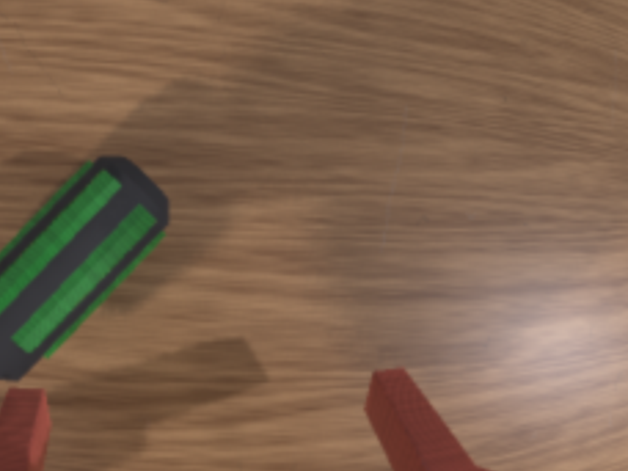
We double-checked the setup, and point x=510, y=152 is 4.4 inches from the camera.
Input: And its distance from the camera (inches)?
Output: 4.4 inches
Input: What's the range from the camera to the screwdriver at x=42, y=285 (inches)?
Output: about 2.7 inches
